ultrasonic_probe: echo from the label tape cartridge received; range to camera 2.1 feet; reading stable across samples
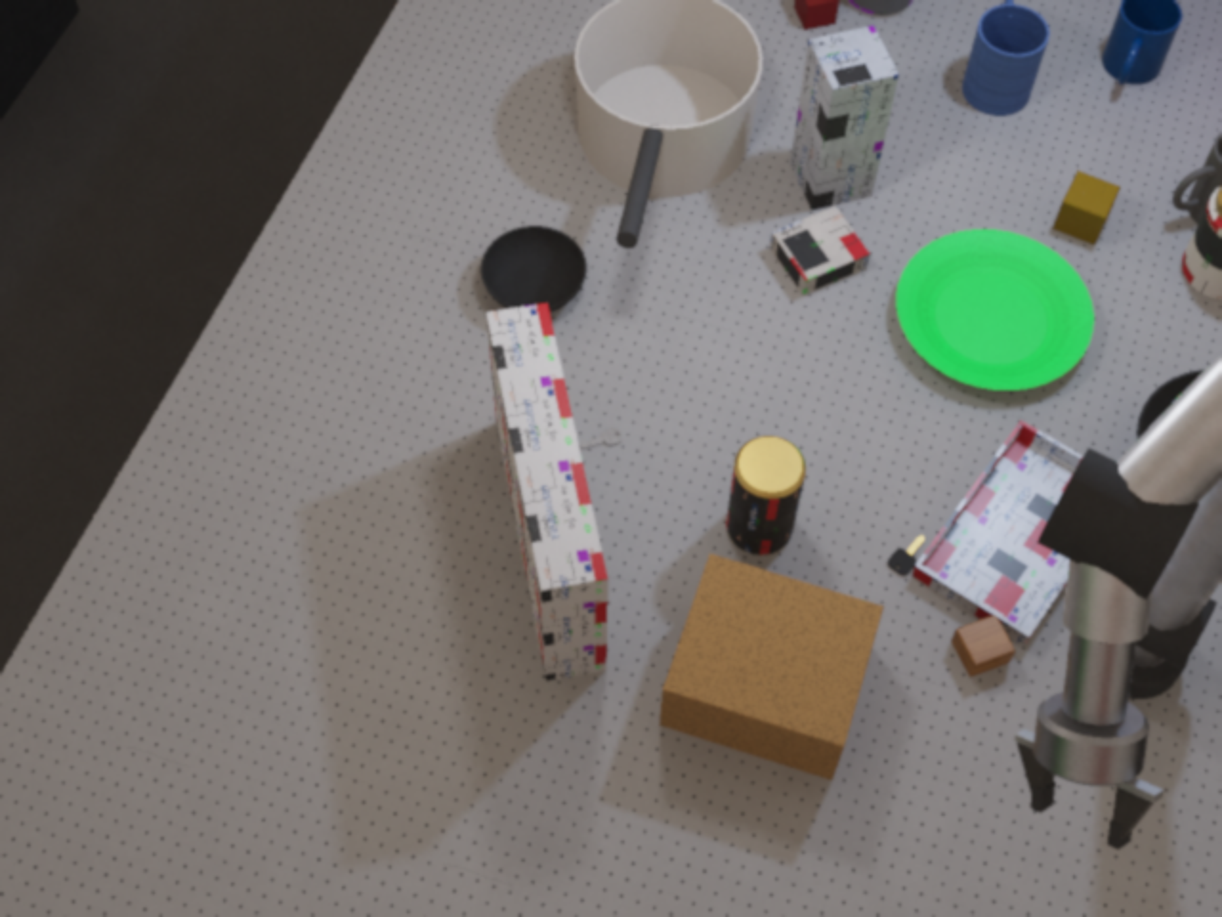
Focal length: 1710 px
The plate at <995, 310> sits 6 feet from the camera.
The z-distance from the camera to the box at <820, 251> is 6 feet.
